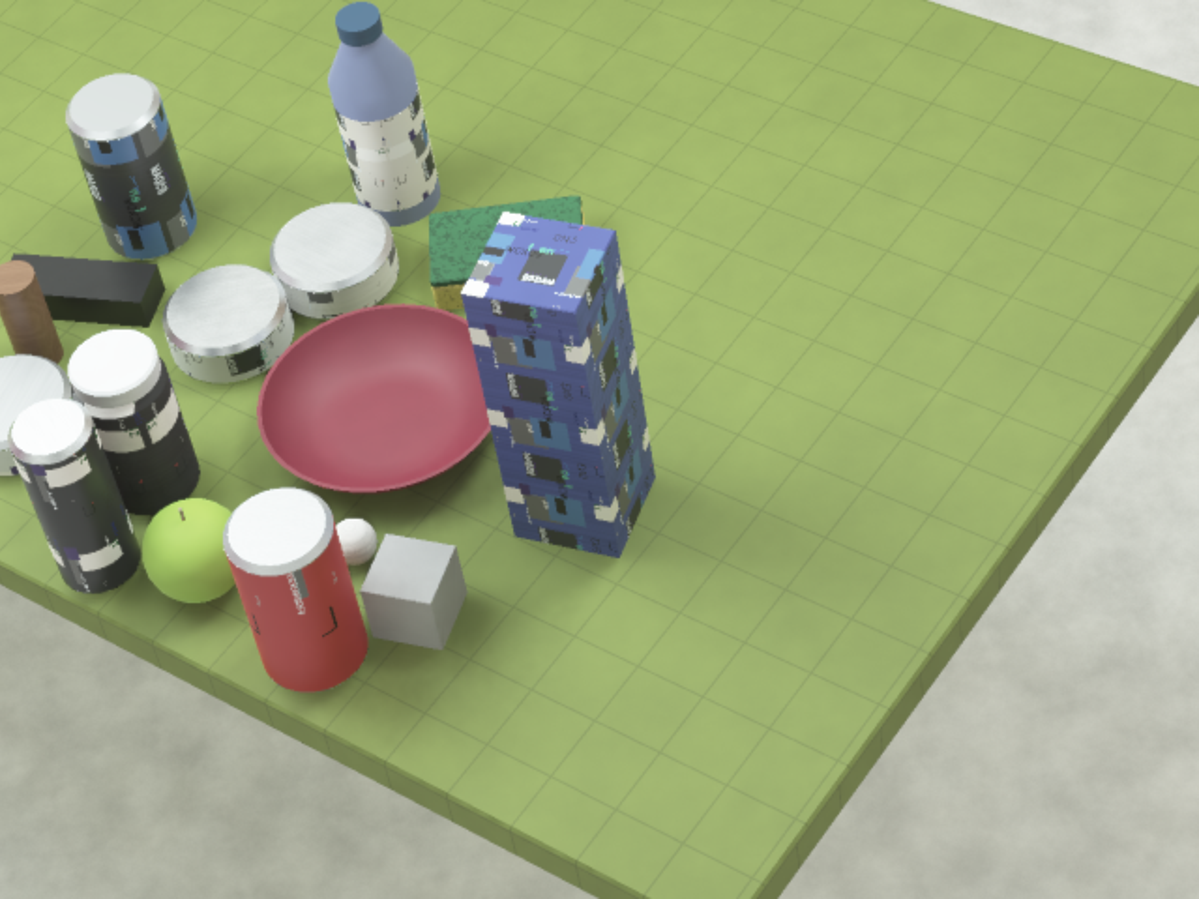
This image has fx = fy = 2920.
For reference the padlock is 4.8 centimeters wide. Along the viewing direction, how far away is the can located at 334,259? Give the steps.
True size ≈ 8.2 cm
Endpoints: (276, 278), (392, 241)
Size in the image = sqrt((392 - 276)^2 + (278 - 241)^2) = 122 px
Distance = focal length * true size / size in the image = 2920 * 8.2 / 122 = 196.3 cm
